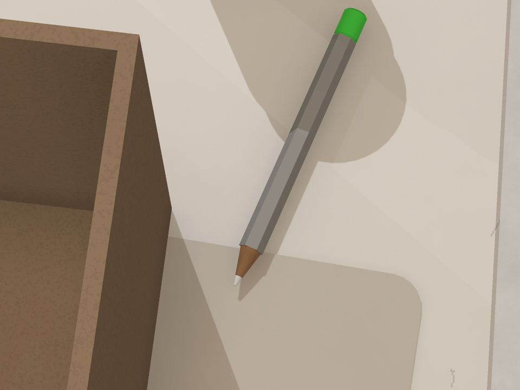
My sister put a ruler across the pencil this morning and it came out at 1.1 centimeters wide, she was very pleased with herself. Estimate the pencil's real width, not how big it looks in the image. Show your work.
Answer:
Physical span: about 1.1 cm (your figure)
Answer: 1.1 cm
